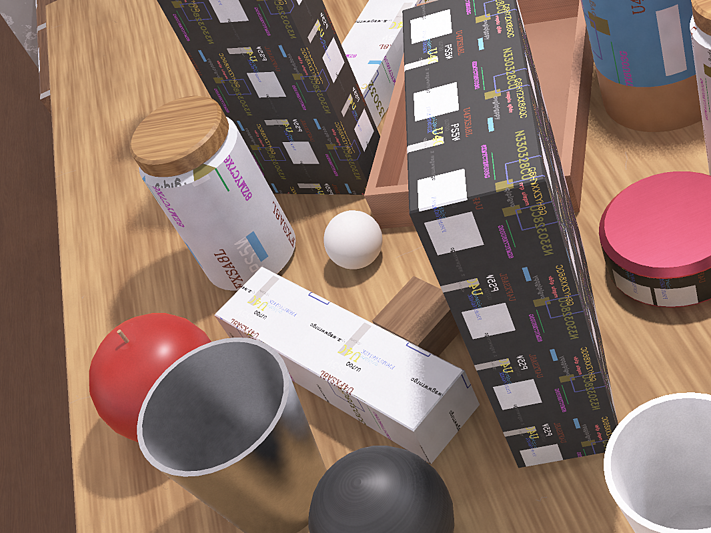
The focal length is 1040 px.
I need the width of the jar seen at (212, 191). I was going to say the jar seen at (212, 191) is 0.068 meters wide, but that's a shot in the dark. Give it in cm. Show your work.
Depth ~ 68.7 cm
Edge pixels: (168, 218), (258, 168)
Span in the image = sqrt((258 - 168)**2 + (218 - 168)**2) = 103 px
Actual span = depth * span in the image / focal length = 68.7 * 103 / 1040 = 6.8 cm
